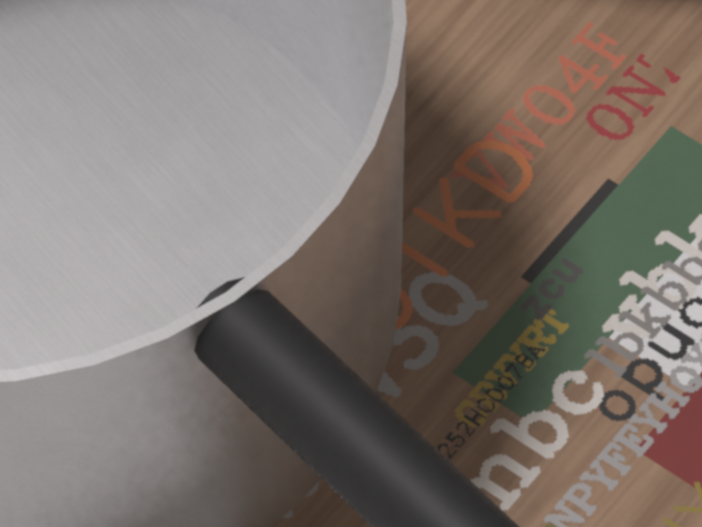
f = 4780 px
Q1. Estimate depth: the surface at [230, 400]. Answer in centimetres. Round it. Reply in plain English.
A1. It's roughly 110 centimetres from the lens.

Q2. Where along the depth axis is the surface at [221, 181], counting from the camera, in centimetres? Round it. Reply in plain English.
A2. Maybe 121 centimetres.

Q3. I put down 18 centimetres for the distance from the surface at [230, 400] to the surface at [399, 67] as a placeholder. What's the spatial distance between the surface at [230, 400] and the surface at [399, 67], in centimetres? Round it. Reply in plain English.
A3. Just about 9 centimetres.

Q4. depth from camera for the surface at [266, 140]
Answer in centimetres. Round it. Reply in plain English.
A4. The depth is 122 centimetres.

